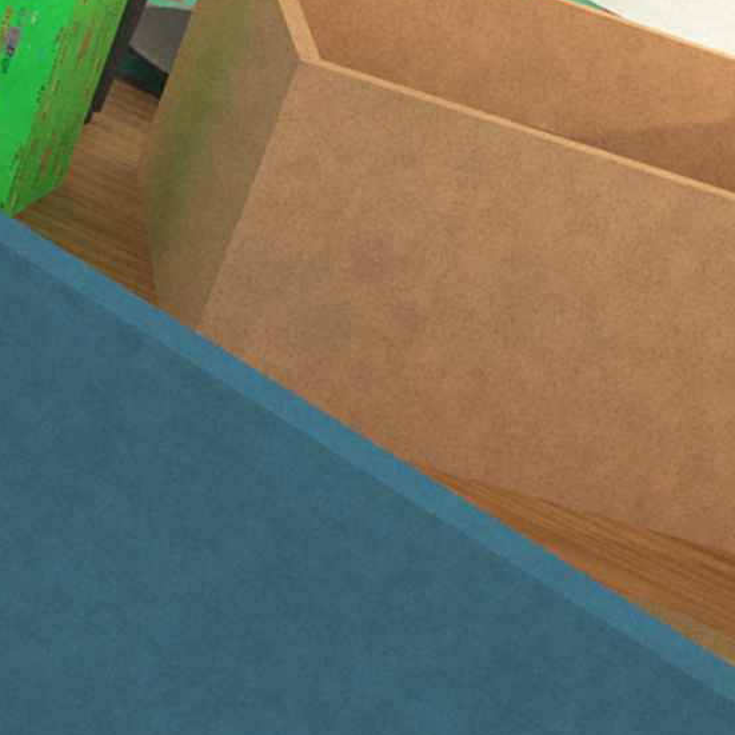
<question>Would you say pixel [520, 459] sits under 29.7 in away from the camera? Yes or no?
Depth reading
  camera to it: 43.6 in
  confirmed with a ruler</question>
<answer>No</answer>
